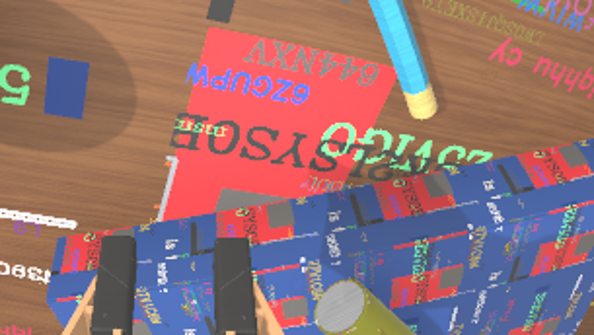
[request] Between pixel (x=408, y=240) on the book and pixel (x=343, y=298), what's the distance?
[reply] 2.9cm
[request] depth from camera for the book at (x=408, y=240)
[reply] 19.5cm
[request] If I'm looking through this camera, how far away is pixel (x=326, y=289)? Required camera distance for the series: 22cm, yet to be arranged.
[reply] 20.4cm
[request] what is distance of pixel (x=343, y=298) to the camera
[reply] 19.5cm
